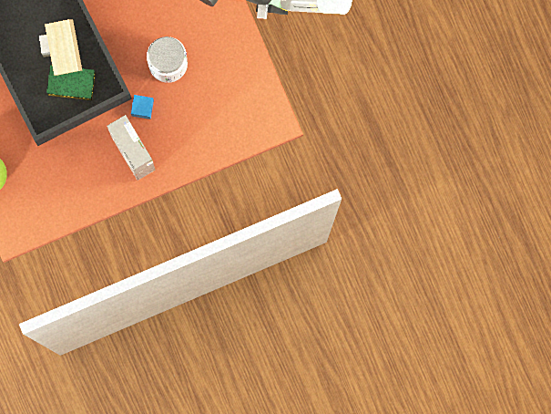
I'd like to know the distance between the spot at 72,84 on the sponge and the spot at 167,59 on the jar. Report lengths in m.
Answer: 0.2 m.
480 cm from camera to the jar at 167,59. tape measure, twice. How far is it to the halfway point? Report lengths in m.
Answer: 2.4 m.
